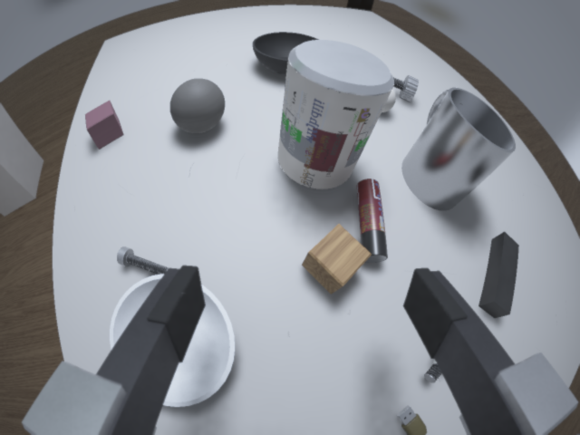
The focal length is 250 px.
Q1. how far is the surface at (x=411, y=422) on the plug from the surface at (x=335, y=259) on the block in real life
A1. 14.6 centimetres.

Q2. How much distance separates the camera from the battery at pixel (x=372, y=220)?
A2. 19 centimetres.

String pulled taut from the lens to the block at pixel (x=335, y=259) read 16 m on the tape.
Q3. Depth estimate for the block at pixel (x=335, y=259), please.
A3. 16 m can't be right. It looks like about 15.9 centimetres.

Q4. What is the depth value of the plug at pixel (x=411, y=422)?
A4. 12.7 centimetres.

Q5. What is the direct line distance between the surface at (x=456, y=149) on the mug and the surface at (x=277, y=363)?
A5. 21.4 centimetres.

